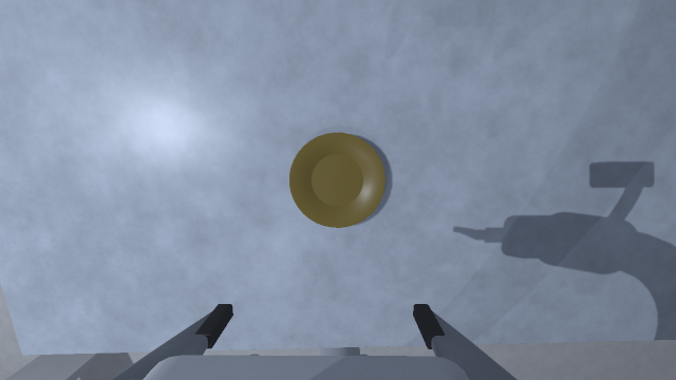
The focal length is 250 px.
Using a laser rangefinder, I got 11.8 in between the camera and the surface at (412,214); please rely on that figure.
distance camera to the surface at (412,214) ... 11.8 in.
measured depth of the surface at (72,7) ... 10.4 in.
